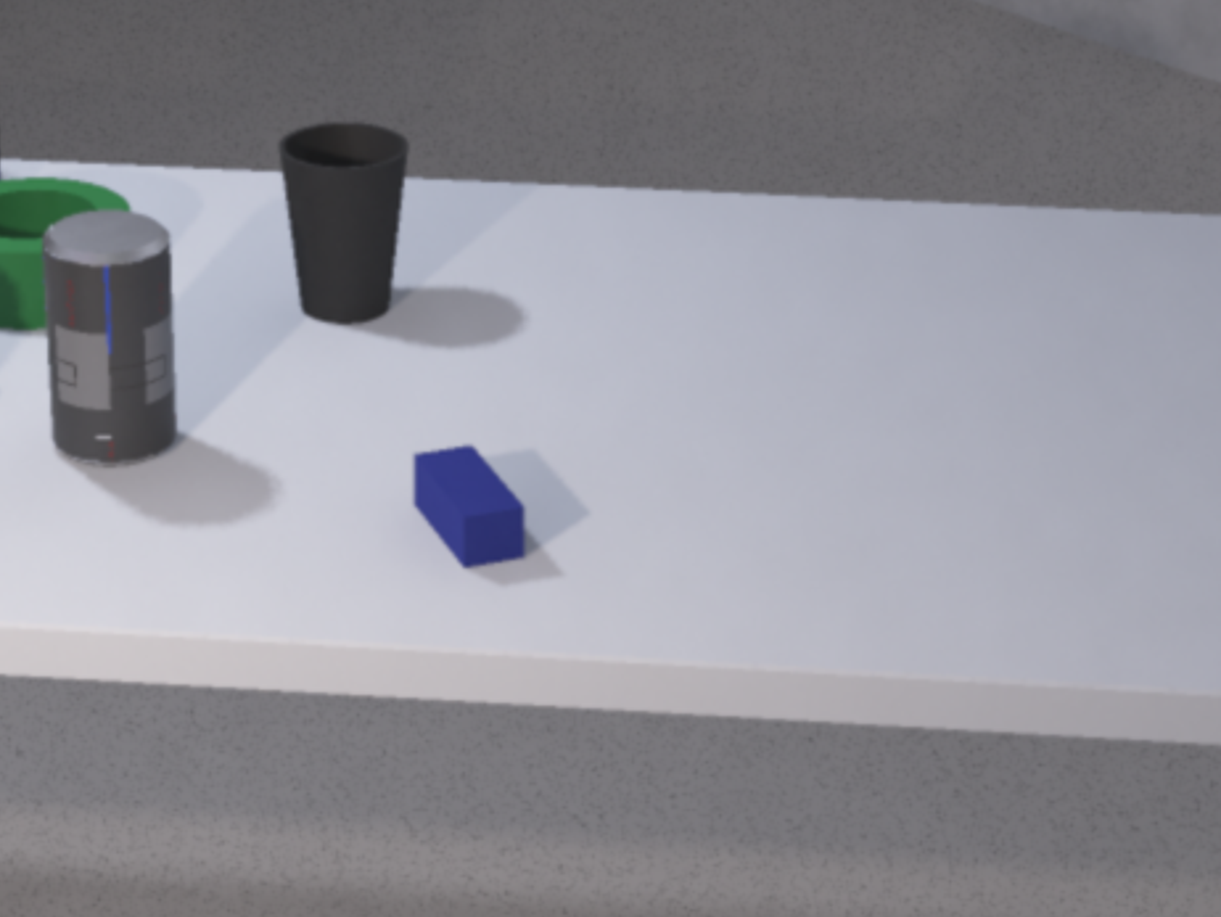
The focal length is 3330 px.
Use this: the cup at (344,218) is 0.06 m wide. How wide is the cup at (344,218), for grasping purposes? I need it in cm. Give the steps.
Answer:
Physical span = 6.0 cm (your figure)
No estimate is needed, so the answer is 6.0 cm.
